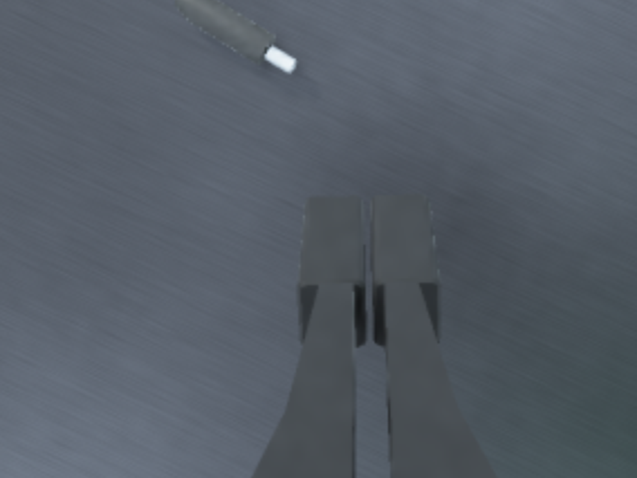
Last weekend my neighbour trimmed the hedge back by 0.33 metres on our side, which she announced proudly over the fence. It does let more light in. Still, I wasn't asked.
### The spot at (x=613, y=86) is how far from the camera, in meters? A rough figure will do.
0.33

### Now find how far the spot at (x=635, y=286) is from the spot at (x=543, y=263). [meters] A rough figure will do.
0.03

